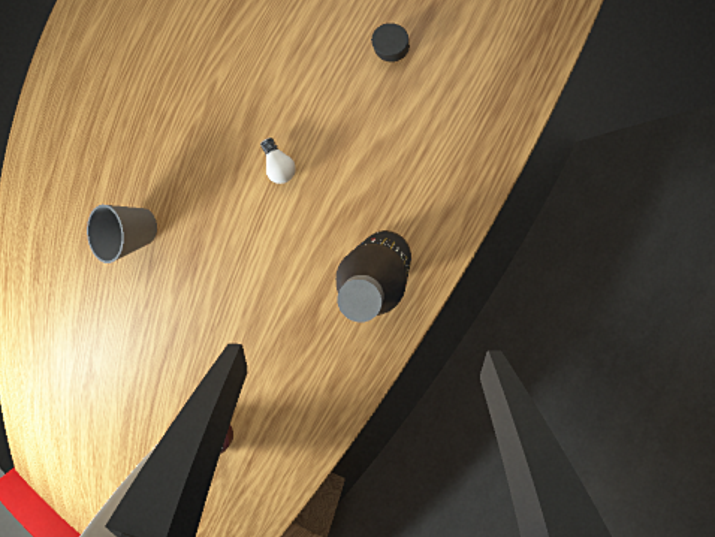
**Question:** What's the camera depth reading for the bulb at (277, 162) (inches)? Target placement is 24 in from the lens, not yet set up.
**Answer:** 15 in.

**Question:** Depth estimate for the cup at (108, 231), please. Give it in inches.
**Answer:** 16.8 in.

